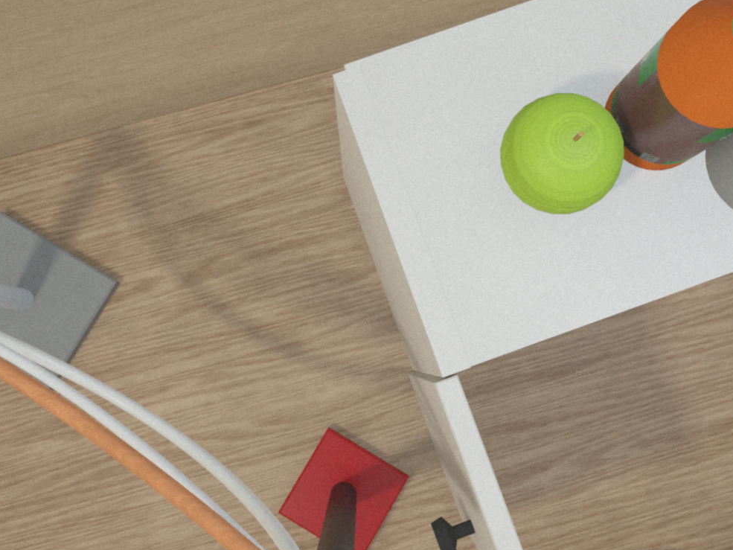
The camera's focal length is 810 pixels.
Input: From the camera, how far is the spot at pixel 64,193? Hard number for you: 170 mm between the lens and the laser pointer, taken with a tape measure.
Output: 744 mm
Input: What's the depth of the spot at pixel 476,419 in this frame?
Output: 725 mm
